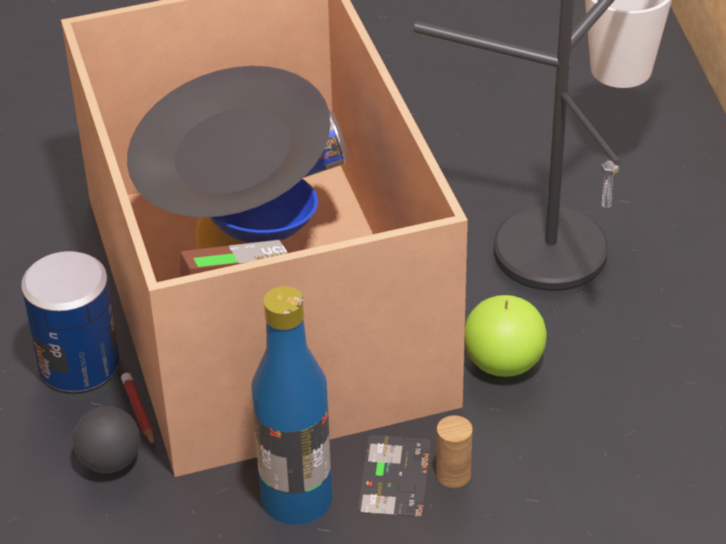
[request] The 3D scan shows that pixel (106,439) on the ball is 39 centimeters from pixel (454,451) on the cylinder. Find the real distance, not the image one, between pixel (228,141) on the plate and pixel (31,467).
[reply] 46 centimeters
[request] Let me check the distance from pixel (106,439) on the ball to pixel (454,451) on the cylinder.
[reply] 39 centimeters
